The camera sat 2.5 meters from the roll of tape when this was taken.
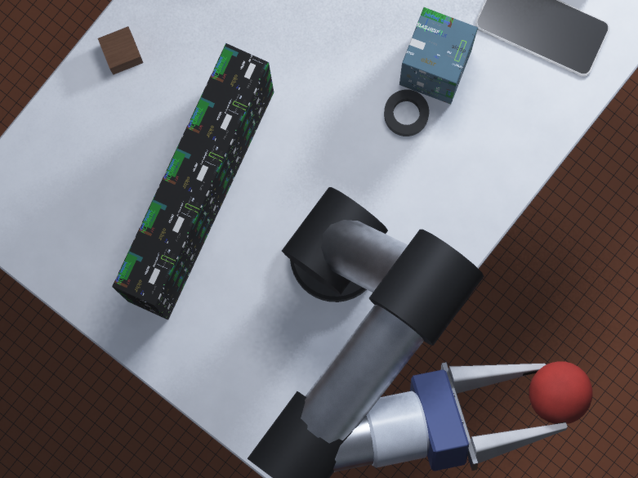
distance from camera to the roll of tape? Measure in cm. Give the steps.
Depth: about 250.0 cm (as stated)
So the depth is 250.0 cm.
